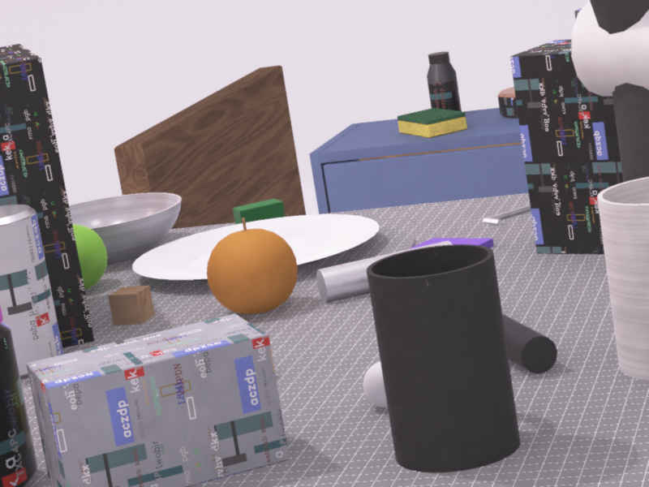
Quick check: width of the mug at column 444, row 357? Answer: Roughly 2.8 inches.
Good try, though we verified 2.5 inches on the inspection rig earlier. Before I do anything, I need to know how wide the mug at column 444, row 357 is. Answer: 2.5 inches.
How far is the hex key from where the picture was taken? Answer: Roughly 59.4 inches.
